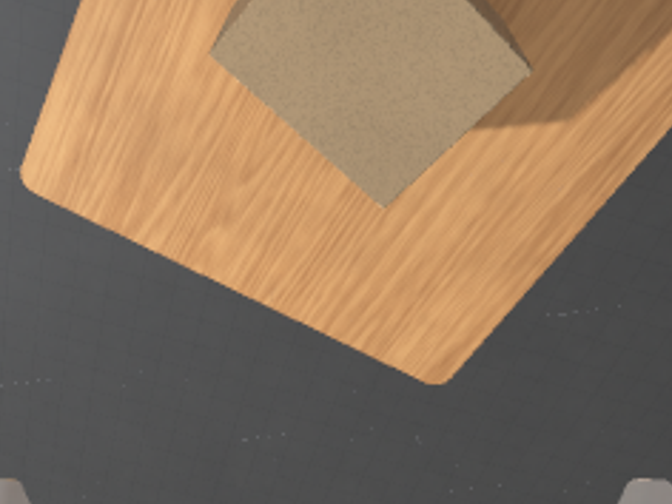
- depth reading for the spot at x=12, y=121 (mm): 484
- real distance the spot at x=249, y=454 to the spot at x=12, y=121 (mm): 306
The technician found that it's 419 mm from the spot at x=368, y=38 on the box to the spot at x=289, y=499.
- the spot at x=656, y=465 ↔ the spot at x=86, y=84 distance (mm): 507
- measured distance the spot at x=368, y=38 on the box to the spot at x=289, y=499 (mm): 419
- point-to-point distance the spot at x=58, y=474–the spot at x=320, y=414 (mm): 234
